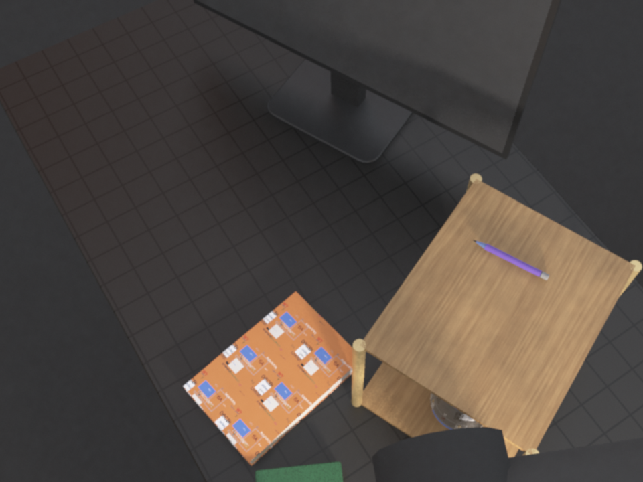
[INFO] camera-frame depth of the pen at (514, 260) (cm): 88.9
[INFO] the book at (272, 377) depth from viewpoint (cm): 105.4
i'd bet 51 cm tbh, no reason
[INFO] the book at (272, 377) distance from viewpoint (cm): 105.4
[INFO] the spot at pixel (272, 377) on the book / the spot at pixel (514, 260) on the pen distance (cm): 37.9
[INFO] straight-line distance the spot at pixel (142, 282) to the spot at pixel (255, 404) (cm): 26.9
